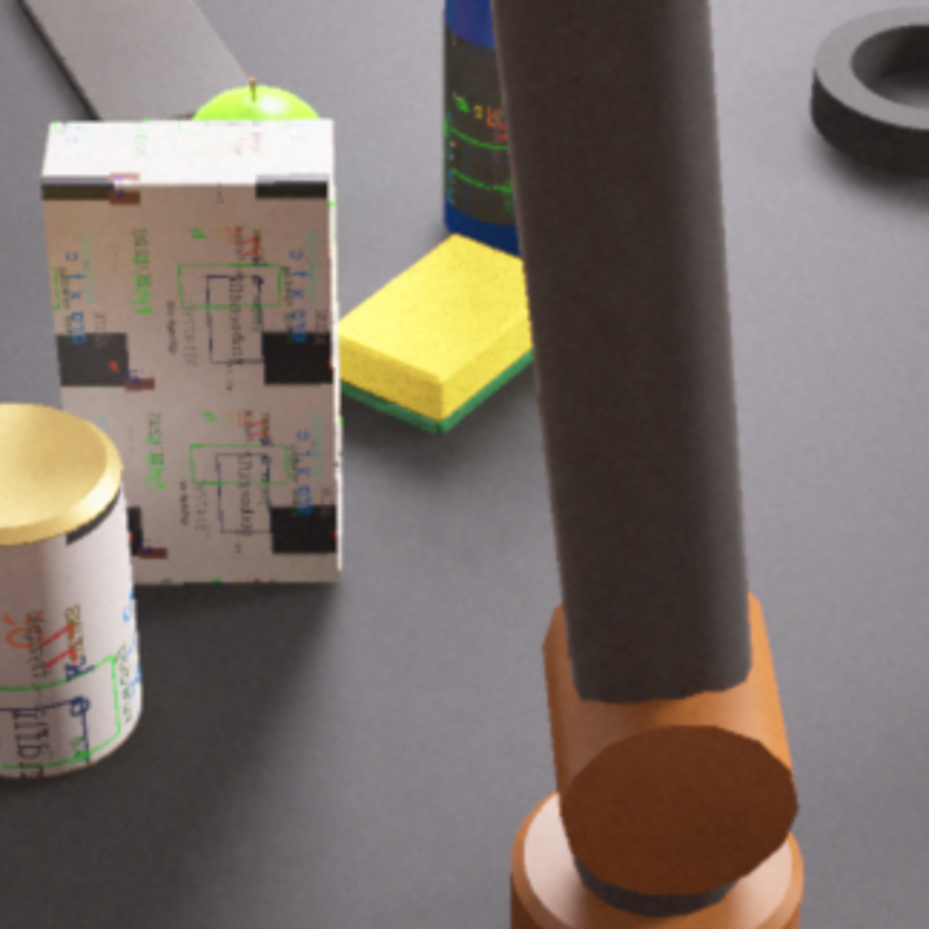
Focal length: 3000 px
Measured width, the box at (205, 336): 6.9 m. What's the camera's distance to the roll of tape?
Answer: 1.287 m
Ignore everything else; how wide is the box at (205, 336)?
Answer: It looks closer to 0.096 m, so I'd double-check that 6.9 m.
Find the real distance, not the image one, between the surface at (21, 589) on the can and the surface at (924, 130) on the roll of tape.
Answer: 0.52 m
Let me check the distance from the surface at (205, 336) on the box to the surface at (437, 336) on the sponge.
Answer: 0.165 m
